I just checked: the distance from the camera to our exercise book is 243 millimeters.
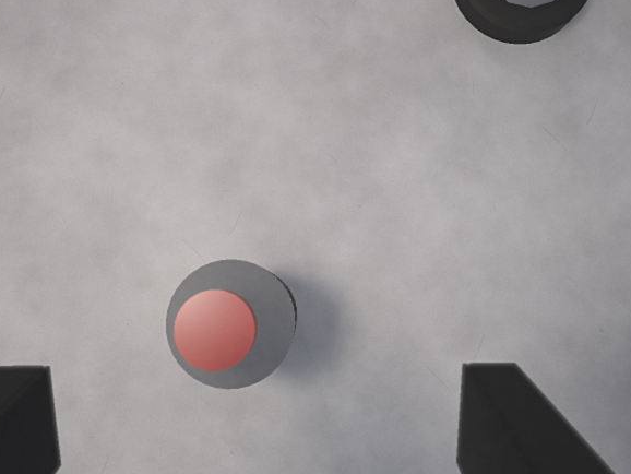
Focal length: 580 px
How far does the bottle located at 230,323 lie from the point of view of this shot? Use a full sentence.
The distance between the lens and the bottle located at 230,323 is 216 millimeters.
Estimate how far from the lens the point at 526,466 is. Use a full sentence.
The distance from the camera to the point at 526,466 is 77 millimeters.
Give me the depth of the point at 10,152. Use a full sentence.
The distance between the lens and the point at 10,152 is 375 millimeters.
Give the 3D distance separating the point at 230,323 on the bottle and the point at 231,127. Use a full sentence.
The direct distance between the point at 230,323 on the bottle and the point at 231,127 works out to 195 millimeters.
